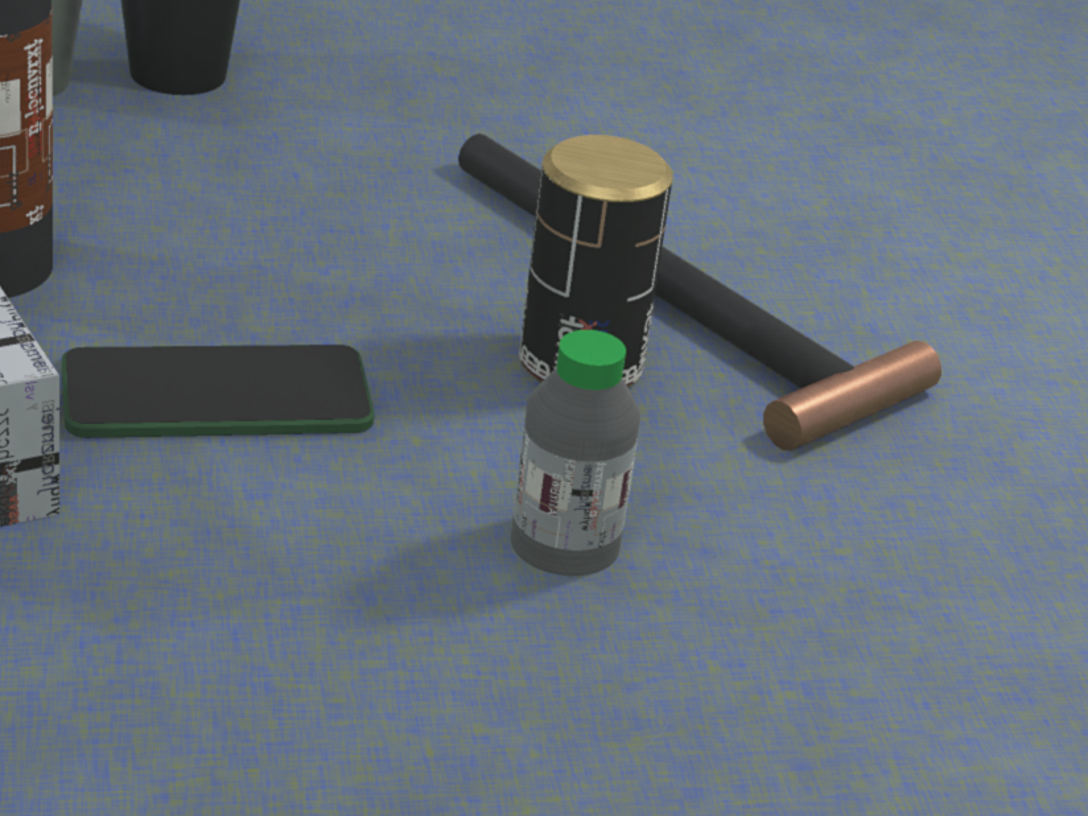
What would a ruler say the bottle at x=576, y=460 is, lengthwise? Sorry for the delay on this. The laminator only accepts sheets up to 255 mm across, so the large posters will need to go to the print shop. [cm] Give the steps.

Depth ≈ 109.5 cm
Endpoints: (561, 575), (594, 330)
Size in pixels = sqrt((594 - 561)^2 + (575 - 330)^2) = 247 px
Focal length ≈ 2400 px
Physical size = depth * size in pixels / focal length = 109.5 * 247 / 2400 = 11.3 cm
